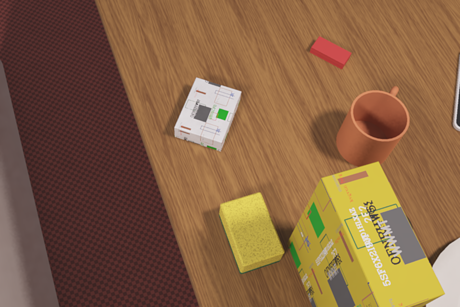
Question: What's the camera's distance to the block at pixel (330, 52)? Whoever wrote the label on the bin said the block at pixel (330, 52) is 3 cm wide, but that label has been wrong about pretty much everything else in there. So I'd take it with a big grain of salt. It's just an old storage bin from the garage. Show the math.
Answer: Physical size ≈ 2.9 cm
Opposite edges: (326, 60), (334, 44)
Apparent size = √((334 - 326)² + (60 - 44)²) = 18 px
Focal length ≈ 550 px
Distance = focal length · physical size / apparent size = 550 · 2.9 / 18 = 88.6 cm
